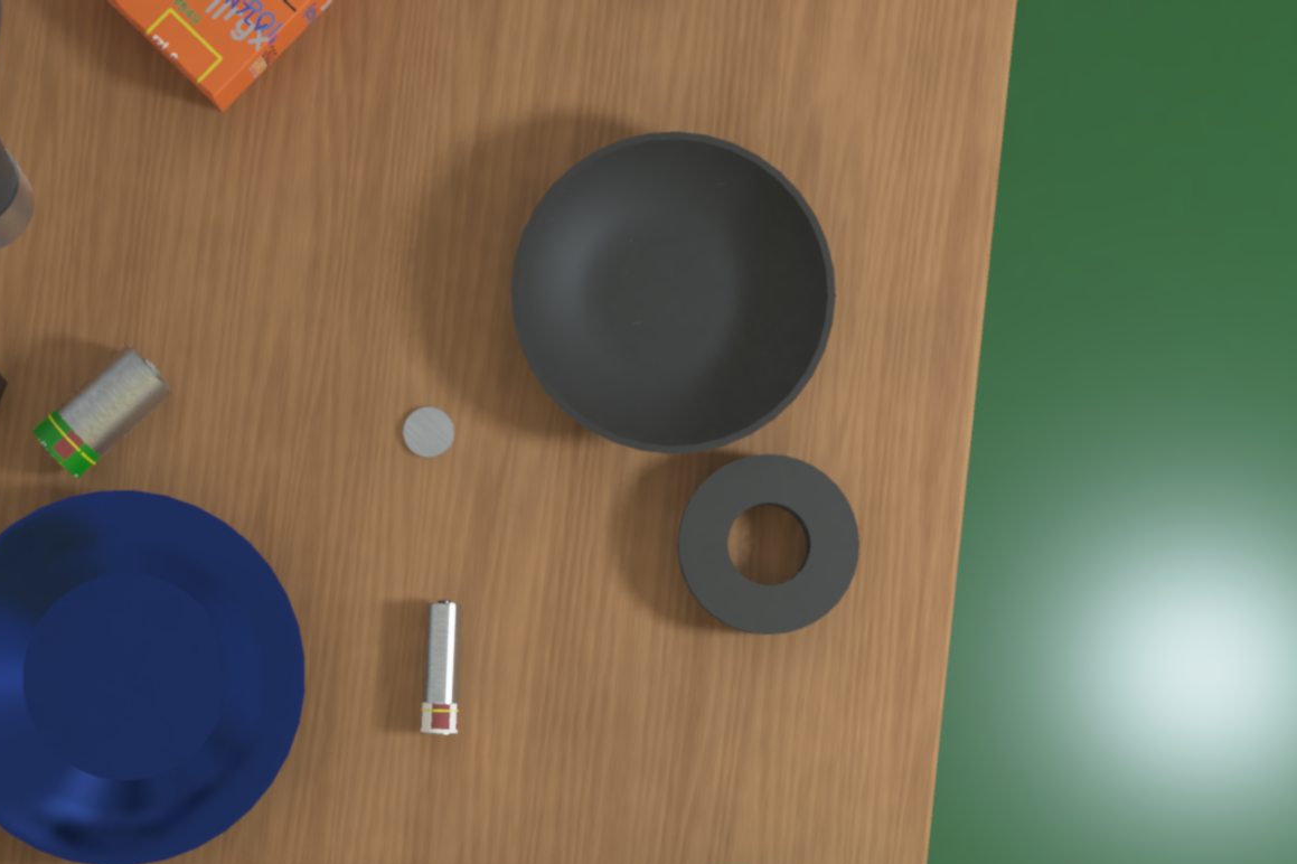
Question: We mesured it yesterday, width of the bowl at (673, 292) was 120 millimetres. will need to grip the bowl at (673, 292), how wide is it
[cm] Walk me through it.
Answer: Actual size ≈ 12.0 cm (your figure)
So the width is 12.0 cm.
